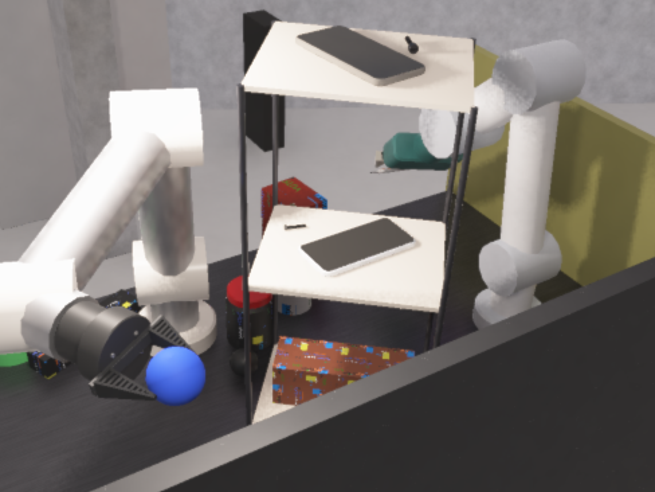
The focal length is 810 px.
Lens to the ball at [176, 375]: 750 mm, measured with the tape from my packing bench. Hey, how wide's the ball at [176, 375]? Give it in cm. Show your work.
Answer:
Depth ≈ 75.0 cm, as given
Edges: (146, 376), (204, 376)
Size in pixels = 204 - 146 = 58 px
Real size = depth · size in pixels / focal length = 75.0 · 58 / 810 = 5.4 cm
